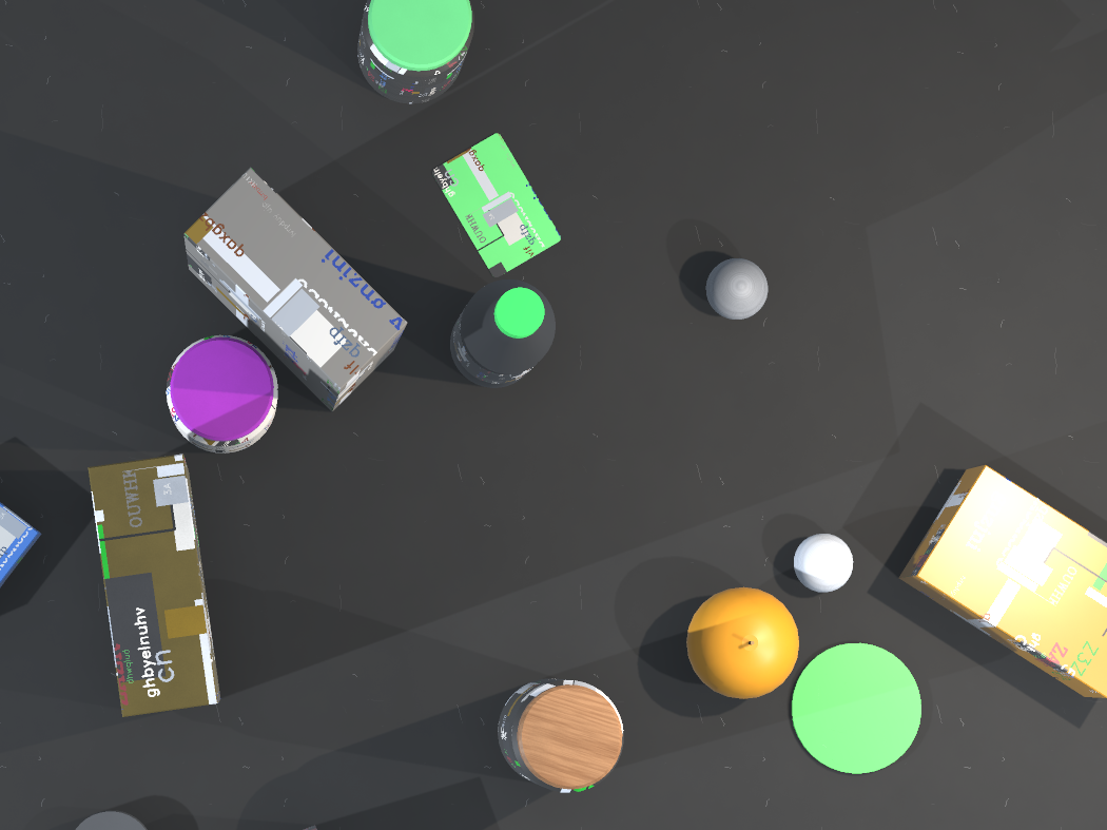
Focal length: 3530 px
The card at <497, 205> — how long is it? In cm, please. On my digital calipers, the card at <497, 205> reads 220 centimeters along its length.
I think there's been a mix-up: it looks like 9 centimeters, not 220 centimeters.
